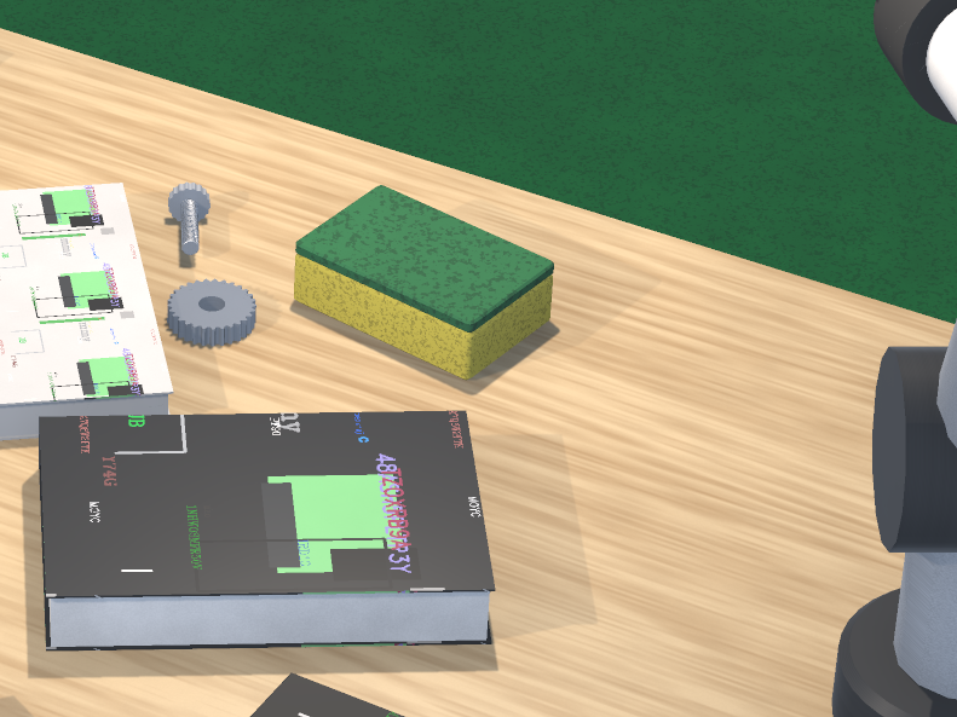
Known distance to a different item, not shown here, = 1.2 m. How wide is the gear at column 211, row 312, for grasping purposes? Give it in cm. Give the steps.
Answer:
Depth ≈ 210.5 cm
Edge pixels: (167, 313), (255, 313)
Size in the image = 255 − 167 = 88 px
Focal length ≈ 4780 px
Actual size = depth × size in the image ÷ focal length = 210.5 × 88 ÷ 4780 = 3.9 cm
